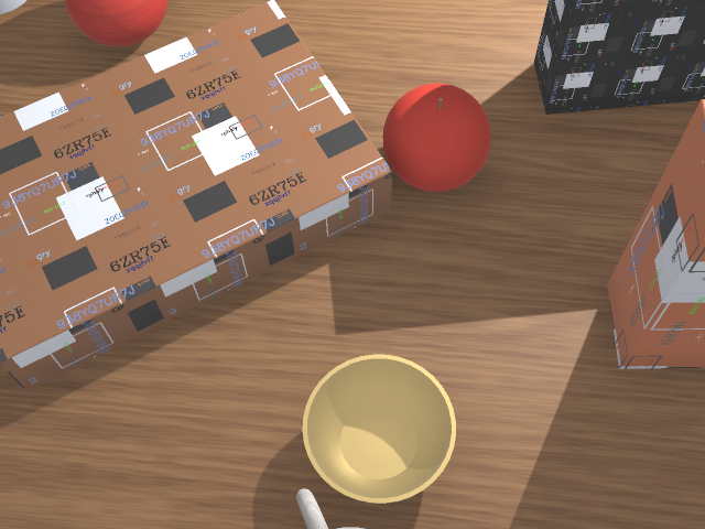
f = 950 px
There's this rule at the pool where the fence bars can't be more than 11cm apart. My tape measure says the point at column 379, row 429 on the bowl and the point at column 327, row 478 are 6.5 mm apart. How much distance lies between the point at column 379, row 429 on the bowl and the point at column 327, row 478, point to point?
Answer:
Roughly 6.5cm. The 6.5 mm figure must have the wrong number or unit.
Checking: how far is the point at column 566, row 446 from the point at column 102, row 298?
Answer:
It's about 33.2cm.
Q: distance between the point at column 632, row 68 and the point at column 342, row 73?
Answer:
Roughly 23.5cm in a straight line.
